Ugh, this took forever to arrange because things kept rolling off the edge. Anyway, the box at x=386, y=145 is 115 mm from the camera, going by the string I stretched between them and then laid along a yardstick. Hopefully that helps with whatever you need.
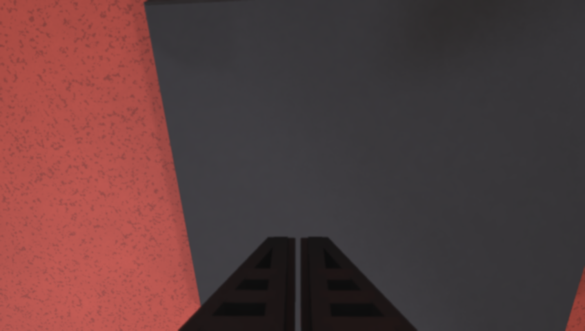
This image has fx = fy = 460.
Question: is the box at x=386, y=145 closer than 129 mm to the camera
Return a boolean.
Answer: true

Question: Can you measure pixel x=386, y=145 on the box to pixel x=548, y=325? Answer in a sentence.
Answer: I get 81 mm.

